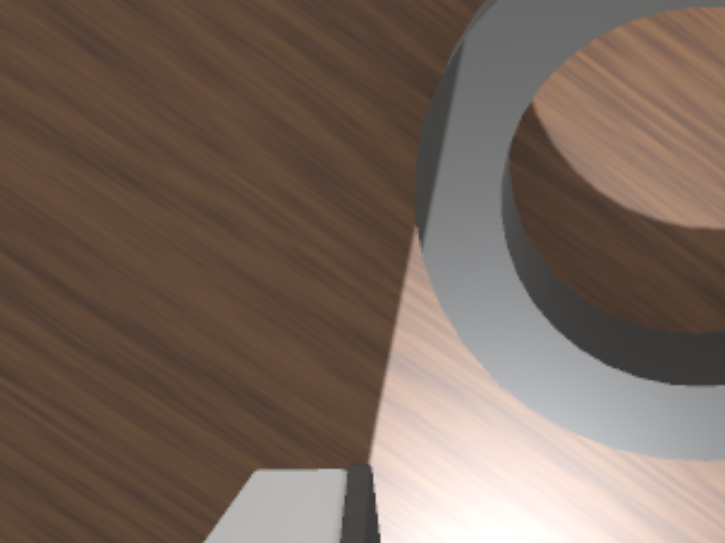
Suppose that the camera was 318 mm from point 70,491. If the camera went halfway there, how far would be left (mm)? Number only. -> 159
